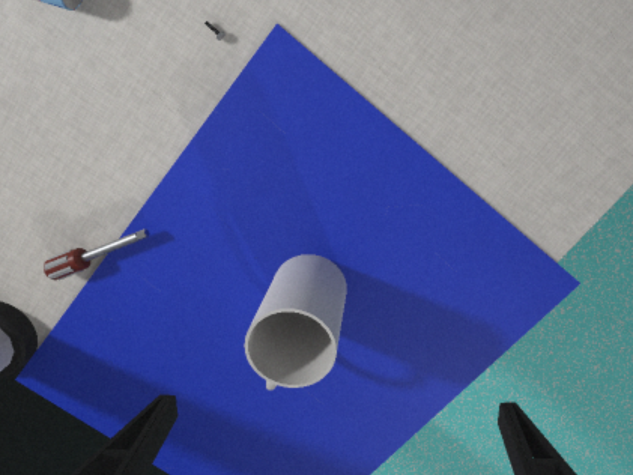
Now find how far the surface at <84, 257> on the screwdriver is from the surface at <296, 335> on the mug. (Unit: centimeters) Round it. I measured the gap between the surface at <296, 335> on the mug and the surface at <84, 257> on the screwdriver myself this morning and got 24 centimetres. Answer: 24
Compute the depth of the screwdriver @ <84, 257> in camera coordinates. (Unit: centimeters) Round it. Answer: 54
